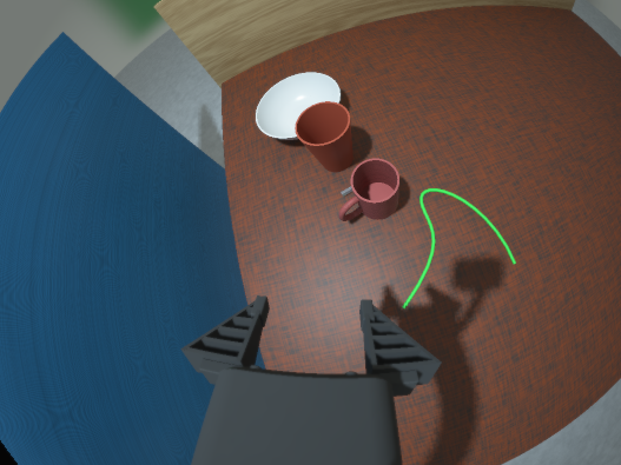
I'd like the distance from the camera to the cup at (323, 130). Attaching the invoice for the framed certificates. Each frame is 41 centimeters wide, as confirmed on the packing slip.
That's 40.5 centimeters.
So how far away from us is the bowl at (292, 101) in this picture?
The camera is 50 centimeters from the bowl at (292, 101).
